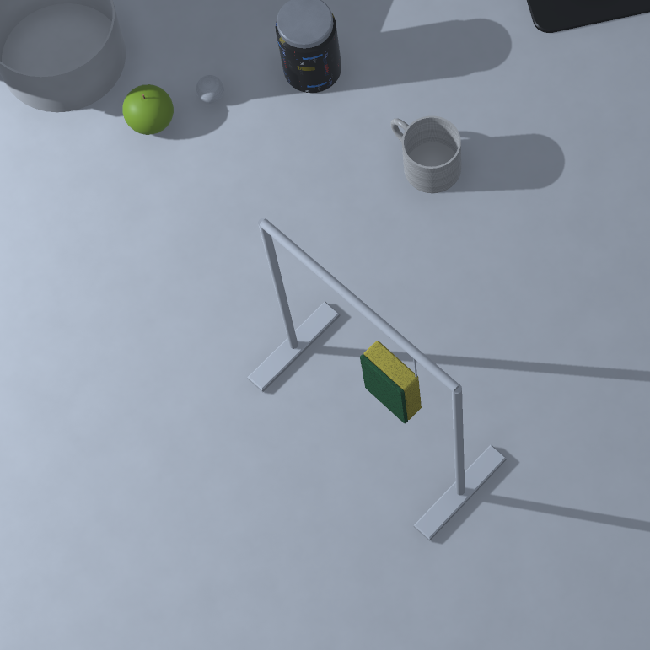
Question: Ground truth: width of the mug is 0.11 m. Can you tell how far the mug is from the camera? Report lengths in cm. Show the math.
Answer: Physical span = 11.0 cm (given)
Edges: (403, 156), (461, 152)
Span in the image = √((461 - 403)² + (156 - 152)²) = 58 px
Focal length ≈ 1900 px
Distance = focal length · physical span / span in the image = 1900 · 11.0 / 58 = 360.3 cm
